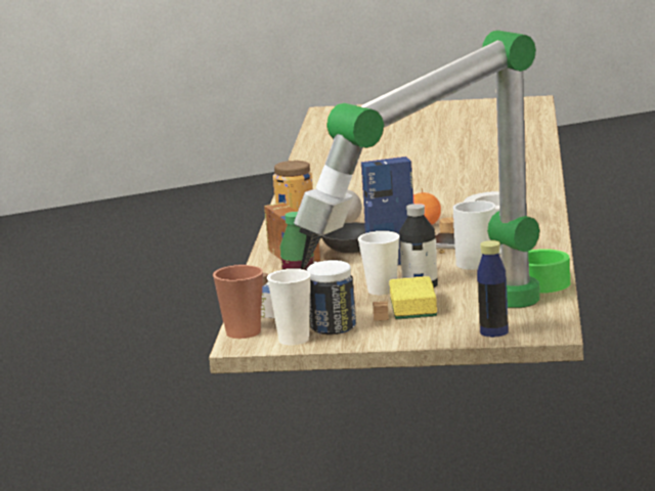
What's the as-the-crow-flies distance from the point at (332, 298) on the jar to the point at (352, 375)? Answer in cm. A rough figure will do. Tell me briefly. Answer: 165cm
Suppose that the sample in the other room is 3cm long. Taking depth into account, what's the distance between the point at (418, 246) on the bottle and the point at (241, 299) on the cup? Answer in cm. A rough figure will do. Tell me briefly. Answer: That's roughly 35cm.
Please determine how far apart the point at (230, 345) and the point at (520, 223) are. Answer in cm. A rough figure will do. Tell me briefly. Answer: approx 51cm
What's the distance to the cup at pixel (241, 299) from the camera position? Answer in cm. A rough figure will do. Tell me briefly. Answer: 312cm.
